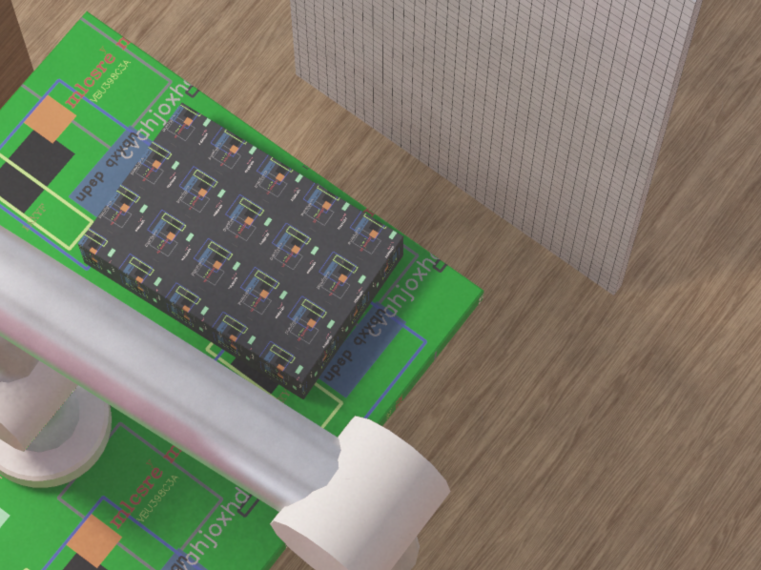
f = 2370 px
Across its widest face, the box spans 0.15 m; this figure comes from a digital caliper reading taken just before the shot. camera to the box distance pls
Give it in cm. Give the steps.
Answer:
Actual size = 15.0 cm (your figure)
Edge pixels: (191, 328), (290, 169)
Size in pixels = sqrt((290 - 191)**2 + (328 - 169)**2) = 187 px
Distance from the camera = focal length * actual size / size in pixels = 2370 * 15.0 / 187 = 190.1 cm
